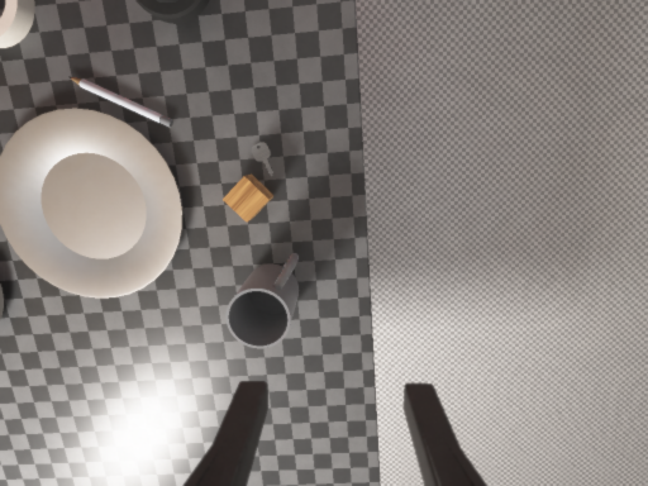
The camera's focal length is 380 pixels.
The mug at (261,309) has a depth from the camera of 497 mm.
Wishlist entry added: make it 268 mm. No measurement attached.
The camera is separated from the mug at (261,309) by 497 mm.
